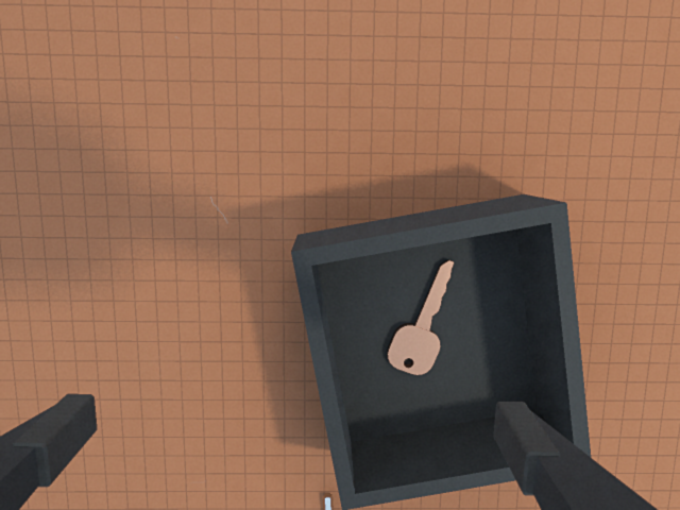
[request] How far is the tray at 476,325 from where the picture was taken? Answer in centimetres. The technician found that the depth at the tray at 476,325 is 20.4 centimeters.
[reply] 20.4 centimeters
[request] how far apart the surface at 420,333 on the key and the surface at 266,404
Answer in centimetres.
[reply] About 6.8 centimeters
